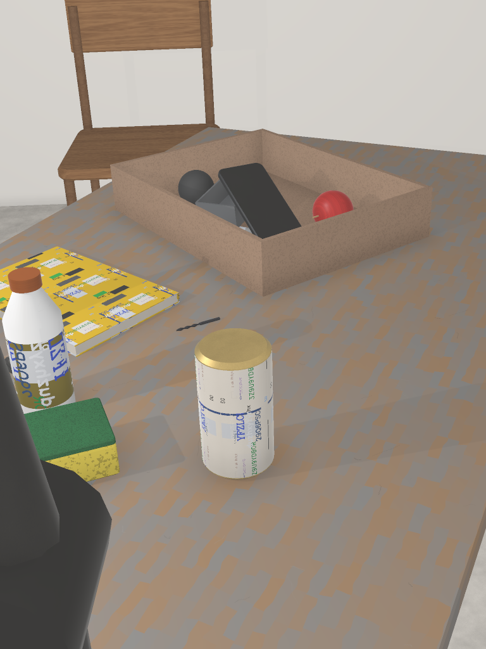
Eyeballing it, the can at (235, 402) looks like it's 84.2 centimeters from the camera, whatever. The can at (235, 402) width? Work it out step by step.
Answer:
Distance from the camera: about 70.8 cm
Opposite edges: (198, 405), (273, 402)
Size in pixels = sqrt((273 - 198)^2 + (405 - 402)^2) = 75 px
Focal length: about 820 px
Real size = distance from the camera * size in pixels / focal length = 70.8 * 75 / 820 = 6.5 cm
